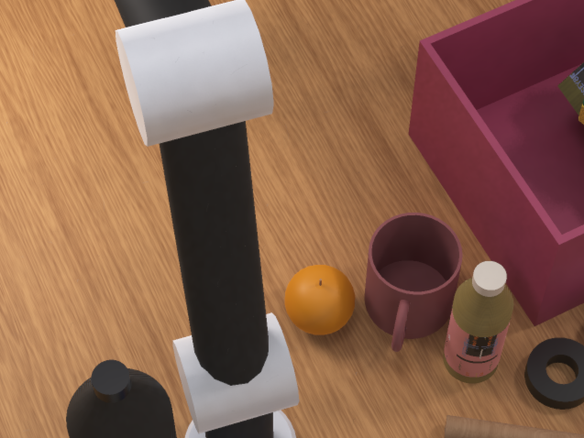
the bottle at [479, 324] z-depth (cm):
149
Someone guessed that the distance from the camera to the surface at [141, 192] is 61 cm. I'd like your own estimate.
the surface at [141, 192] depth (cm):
171
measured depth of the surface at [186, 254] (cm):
122
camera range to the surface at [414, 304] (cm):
156
